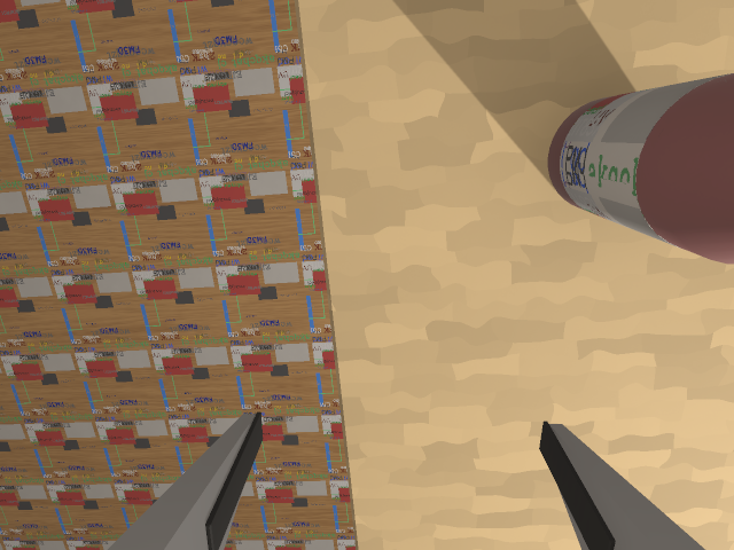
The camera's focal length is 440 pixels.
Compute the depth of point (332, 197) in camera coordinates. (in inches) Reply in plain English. Maybe 7.8 inches.
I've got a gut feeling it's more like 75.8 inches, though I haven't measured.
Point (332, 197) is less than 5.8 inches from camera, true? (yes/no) No
